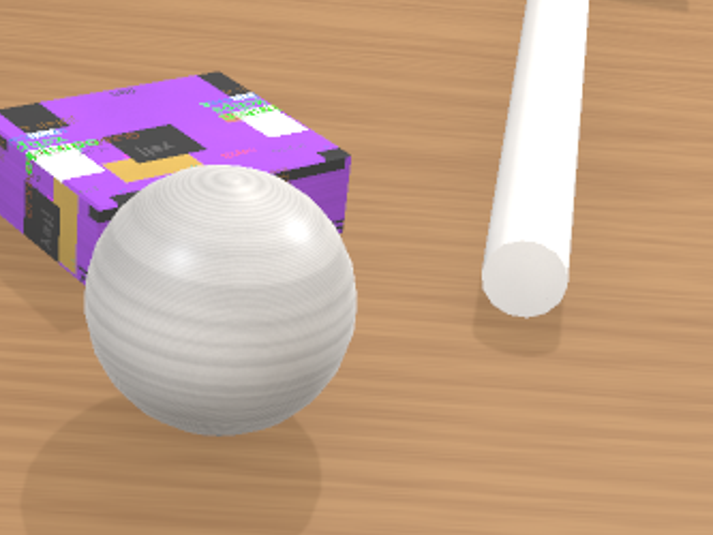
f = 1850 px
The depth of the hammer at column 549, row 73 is 64.3 centimeters.
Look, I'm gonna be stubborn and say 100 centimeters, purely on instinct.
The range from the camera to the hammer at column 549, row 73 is 64.3 centimeters.
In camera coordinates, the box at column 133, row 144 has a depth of 54.9 centimeters.
